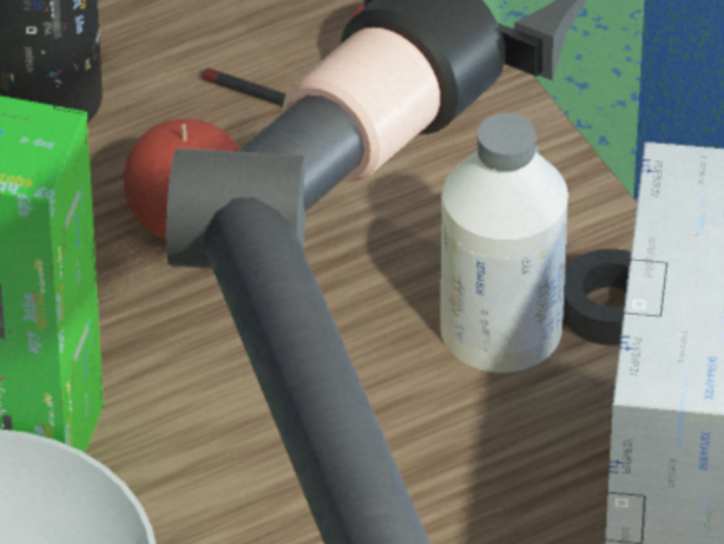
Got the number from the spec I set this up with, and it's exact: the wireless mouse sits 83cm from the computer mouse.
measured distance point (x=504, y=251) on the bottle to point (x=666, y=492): 23cm.
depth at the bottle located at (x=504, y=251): 260cm.
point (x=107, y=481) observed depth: 256cm.
